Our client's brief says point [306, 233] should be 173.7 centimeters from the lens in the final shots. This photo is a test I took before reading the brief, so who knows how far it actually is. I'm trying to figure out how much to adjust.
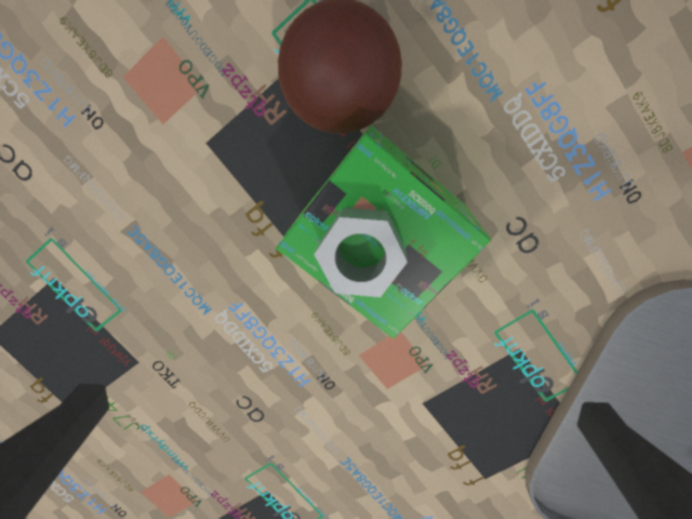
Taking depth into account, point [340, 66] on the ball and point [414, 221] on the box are 6.9 centimeters apart.
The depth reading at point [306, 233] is 19.5 centimeters.
